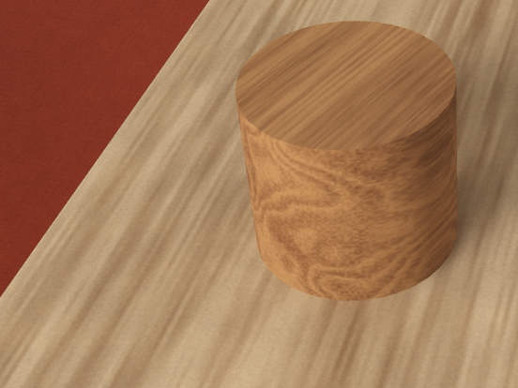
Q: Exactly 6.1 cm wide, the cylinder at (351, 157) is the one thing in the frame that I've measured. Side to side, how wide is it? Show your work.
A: Physical span = 6.1 cm (from the question)
No estimate is needed, so the answer is 6.1 cm.
